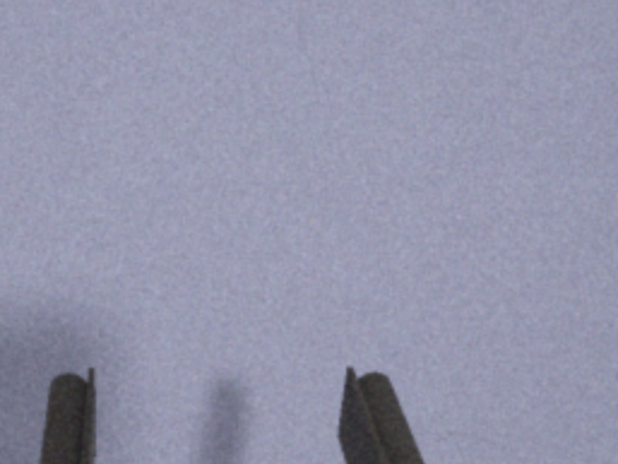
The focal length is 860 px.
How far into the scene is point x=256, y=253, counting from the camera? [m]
0.157
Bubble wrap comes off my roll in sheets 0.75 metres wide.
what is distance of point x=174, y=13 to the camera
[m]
0.16
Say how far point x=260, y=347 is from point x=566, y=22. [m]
0.085
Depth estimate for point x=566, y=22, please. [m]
0.174
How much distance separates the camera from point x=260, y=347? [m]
0.154
